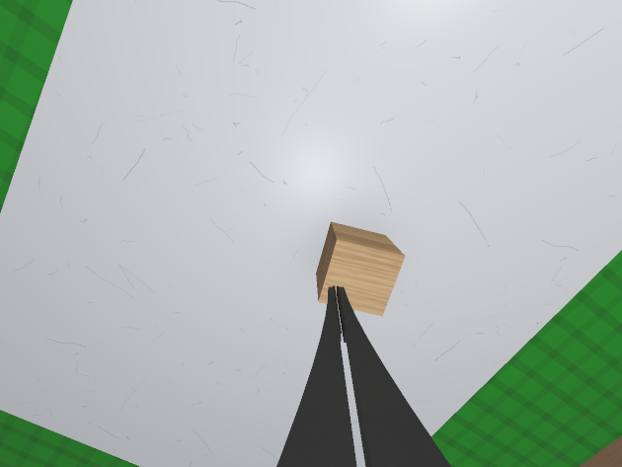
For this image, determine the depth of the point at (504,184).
About 20.8 centimetres from the camera.
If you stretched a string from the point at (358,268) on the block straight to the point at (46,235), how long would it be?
Straight line: 24 centimetres.
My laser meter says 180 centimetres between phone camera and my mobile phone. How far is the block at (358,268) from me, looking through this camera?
Its depth is about 17.7 centimetres.
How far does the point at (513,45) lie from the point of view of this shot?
The camera is 18.2 centimetres from the point at (513,45).
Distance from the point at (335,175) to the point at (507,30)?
Looks like 14.3 centimetres.
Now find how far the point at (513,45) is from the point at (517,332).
Around 22.5 centimetres.
